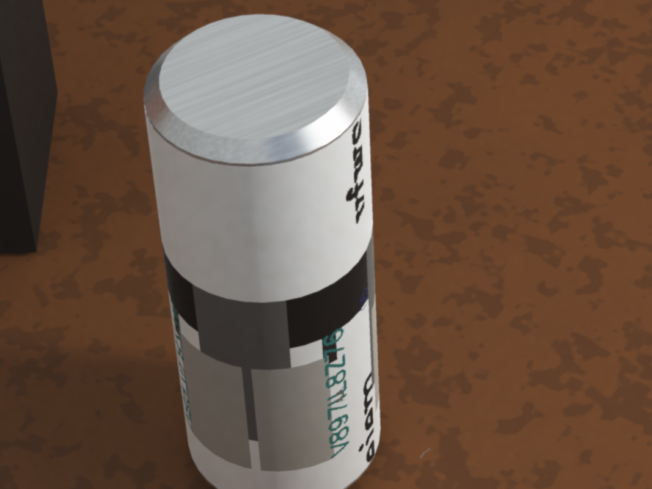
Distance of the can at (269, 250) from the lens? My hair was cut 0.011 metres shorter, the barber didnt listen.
The depth is 0.533 metres.
